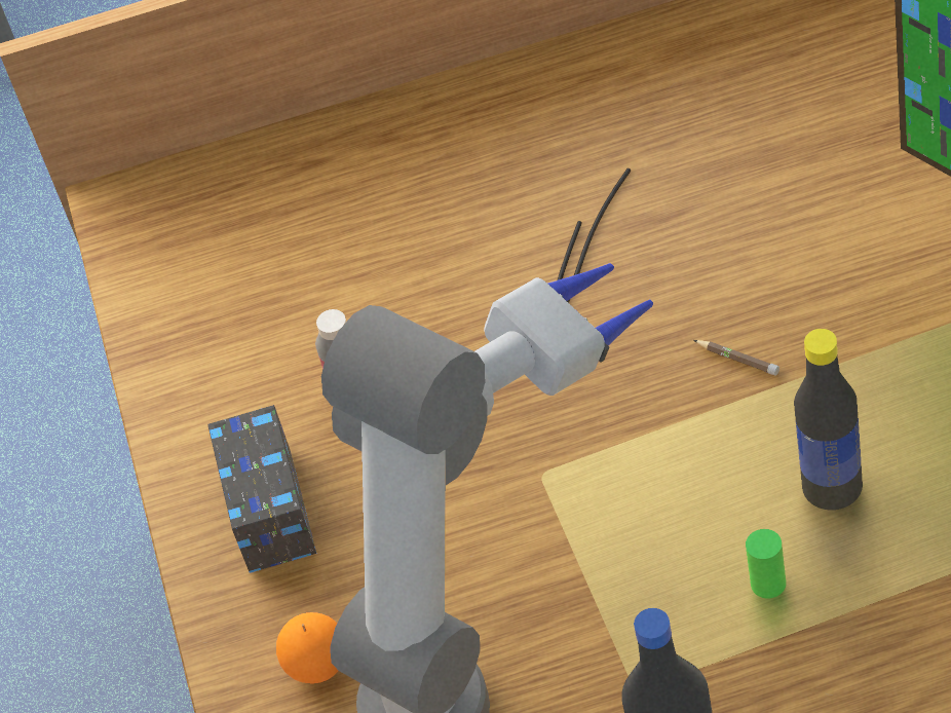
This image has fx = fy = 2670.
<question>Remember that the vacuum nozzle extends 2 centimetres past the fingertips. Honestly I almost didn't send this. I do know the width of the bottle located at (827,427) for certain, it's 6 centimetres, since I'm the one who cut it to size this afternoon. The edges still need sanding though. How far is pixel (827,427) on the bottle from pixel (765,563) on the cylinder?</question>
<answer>15 centimetres</answer>
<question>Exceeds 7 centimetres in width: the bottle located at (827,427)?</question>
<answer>No</answer>
